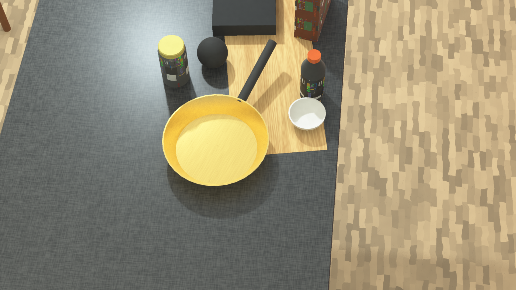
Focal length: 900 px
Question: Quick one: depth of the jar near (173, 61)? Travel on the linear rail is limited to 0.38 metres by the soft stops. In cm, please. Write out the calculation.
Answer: Real span ~ 6.3 cm
Endpoints: (160, 63), (187, 58)
Apparent span = sqrt((187 - 160)**2 + (63 - 58)**2) = 27 px
Depth = focal length * real span / apparent span = 900 * 6.3 / 27 = 210.0 cm
